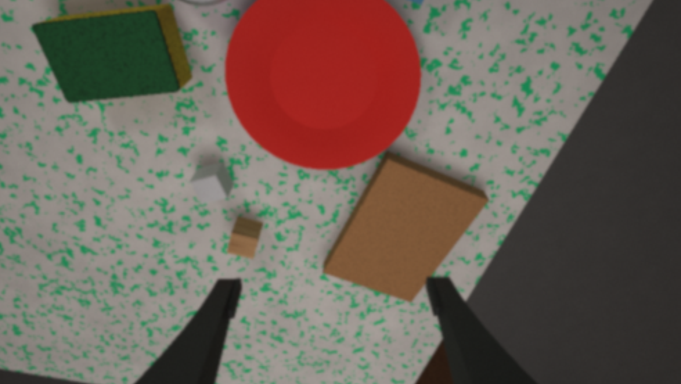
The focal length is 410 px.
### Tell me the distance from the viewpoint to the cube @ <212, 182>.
About 429 mm

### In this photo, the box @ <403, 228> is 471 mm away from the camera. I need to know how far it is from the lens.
471 mm

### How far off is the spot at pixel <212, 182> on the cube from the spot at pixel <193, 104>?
About 82 mm

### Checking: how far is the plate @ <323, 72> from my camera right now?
About 391 mm

